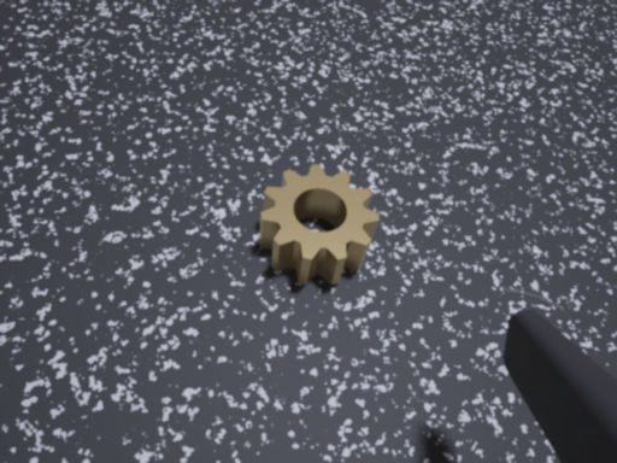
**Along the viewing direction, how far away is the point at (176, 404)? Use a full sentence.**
The distance between the lens and the point at (176, 404) is 11.5 cm.

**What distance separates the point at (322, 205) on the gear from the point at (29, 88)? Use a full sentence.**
The distance from the point at (322, 205) on the gear to the point at (29, 88) is 9.8 cm.

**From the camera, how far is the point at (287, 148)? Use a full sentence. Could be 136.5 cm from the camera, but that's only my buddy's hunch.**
Seen from the camera, the point at (287, 148) lies at a depth of 16 cm.

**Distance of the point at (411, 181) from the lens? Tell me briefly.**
The point at (411, 181) sits 15.8 cm from the camera.

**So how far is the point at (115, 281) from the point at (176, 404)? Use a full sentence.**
Between the point at (115, 281) and the point at (176, 404), the distance is 3.5 cm.

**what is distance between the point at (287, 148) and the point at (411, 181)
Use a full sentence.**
Going straight from the point at (287, 148) to the point at (411, 181) covers 3.8 cm.

